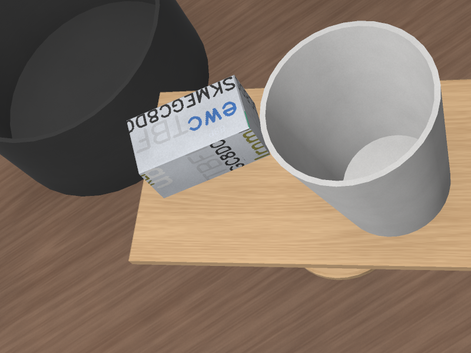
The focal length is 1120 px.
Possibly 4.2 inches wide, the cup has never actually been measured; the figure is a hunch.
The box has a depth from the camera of 25.5 inches.
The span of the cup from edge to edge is 3.5 inches.
